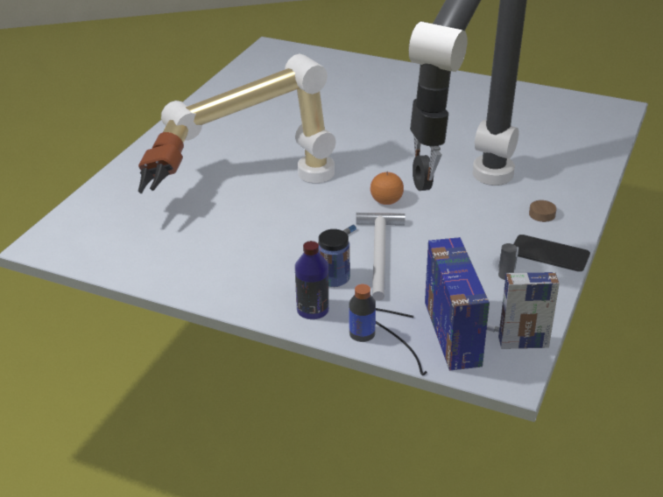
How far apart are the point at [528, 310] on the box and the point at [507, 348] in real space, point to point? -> 0.3 feet.
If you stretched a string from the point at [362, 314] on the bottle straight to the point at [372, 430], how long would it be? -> 2.9 feet.
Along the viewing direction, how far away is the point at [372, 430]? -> 8.5 feet.
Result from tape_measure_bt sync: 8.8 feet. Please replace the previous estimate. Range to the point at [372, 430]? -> 8.8 feet.
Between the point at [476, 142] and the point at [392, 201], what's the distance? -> 0.9 feet.
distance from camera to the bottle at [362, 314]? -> 6.1 feet.
